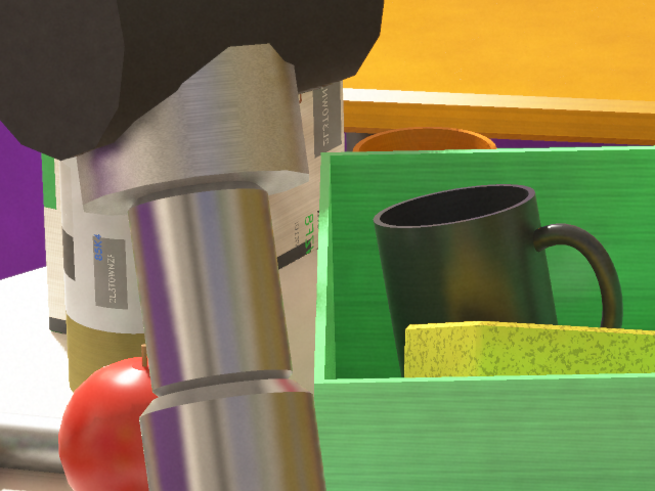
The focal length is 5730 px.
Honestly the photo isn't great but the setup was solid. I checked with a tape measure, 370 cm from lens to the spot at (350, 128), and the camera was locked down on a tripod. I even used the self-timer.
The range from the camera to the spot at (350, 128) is 370 cm.
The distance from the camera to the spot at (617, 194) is 279 cm.
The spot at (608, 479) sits 252 cm from the camera.
